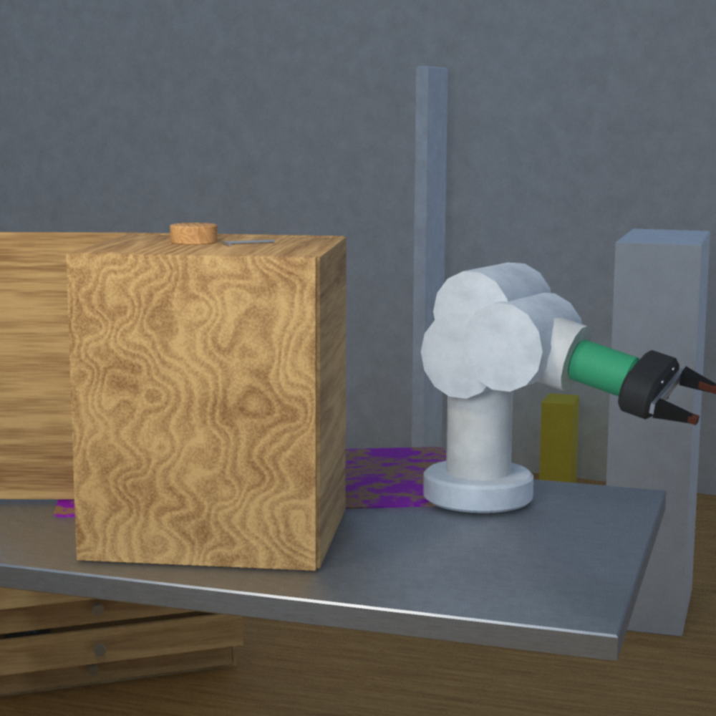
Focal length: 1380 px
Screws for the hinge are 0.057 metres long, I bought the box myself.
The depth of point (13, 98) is 5.8 metres.
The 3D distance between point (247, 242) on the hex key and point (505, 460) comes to 0.4 metres.
